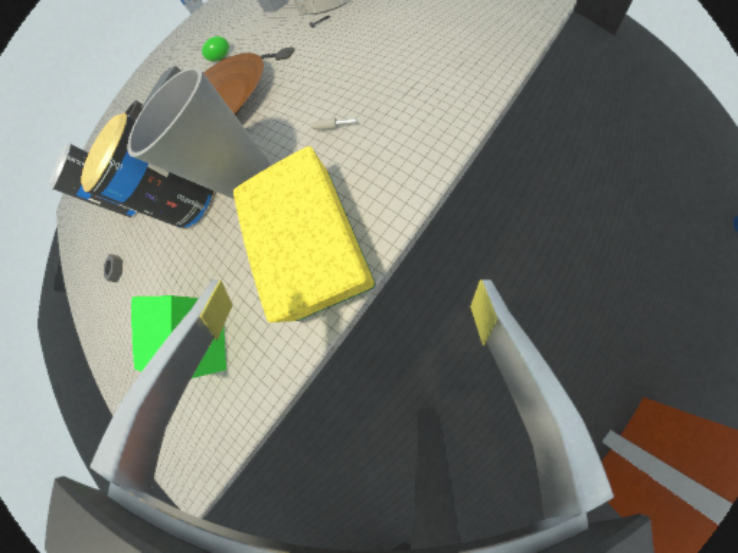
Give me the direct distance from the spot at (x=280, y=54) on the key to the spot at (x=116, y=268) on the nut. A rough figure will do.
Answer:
Around 34 cm, point to point.
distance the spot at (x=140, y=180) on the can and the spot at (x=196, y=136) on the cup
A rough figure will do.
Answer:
Straight line: 7 cm.
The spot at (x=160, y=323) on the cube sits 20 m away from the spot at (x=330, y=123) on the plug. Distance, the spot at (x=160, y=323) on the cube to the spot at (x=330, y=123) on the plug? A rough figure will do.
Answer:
It looks closer to 20 cm, so I'd double-check that 20 m.
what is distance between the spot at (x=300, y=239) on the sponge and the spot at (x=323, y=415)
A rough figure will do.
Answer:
Somewhere around 108 cm.
